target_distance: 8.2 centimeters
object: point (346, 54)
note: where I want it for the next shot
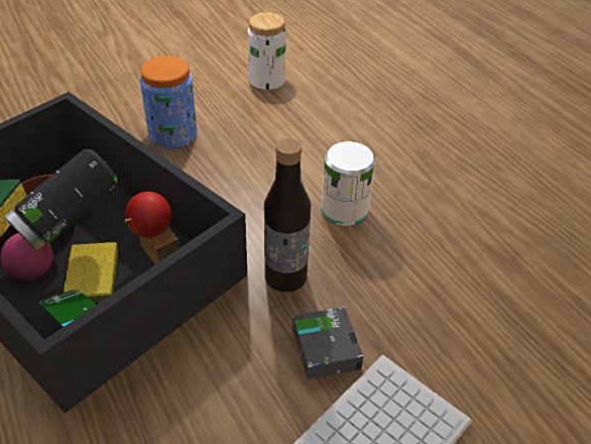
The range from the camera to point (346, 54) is 138.3 centimeters.
